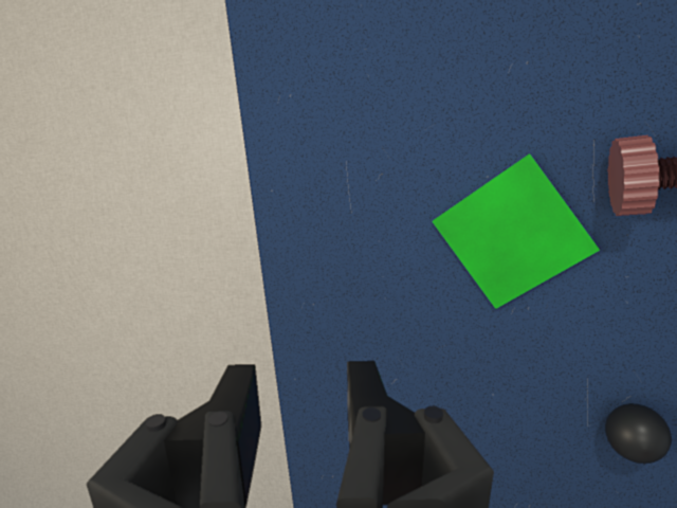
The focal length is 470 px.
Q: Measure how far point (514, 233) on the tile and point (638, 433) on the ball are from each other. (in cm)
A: roughly 15.6cm
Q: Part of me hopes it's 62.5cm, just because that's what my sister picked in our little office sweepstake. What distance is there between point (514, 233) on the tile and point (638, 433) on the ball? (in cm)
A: roughly 15.6cm
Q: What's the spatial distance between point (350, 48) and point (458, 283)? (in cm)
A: roughly 19.6cm
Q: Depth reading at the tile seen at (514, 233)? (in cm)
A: roughly 34.2cm
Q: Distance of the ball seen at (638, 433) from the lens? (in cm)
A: roughly 31.8cm
